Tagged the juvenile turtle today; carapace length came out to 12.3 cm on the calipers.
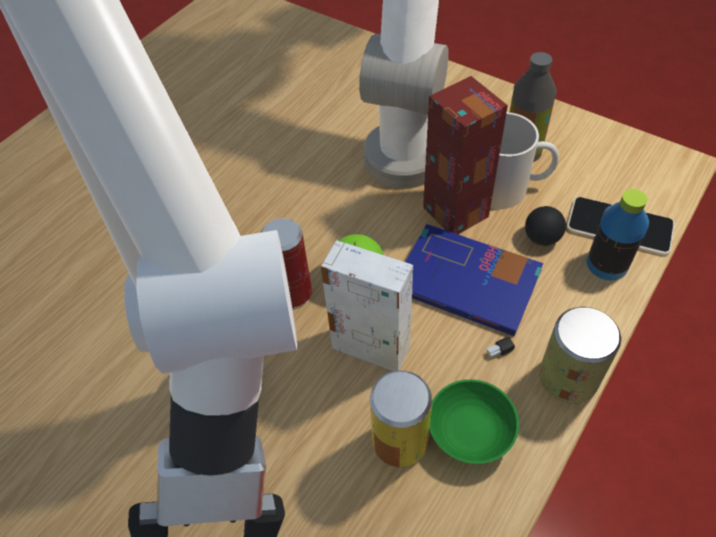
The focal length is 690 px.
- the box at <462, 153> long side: 22.8 cm
